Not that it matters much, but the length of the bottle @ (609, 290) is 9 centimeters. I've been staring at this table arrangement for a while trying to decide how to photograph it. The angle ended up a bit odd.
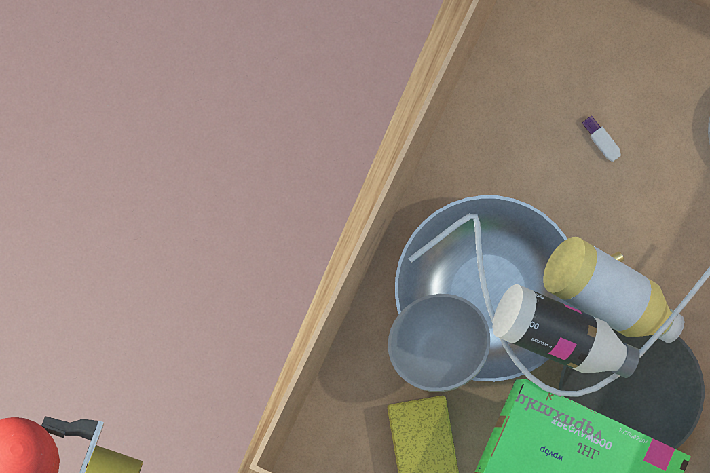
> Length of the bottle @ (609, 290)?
9 centimeters.
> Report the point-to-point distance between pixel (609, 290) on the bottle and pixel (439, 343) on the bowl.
About 13 centimeters.
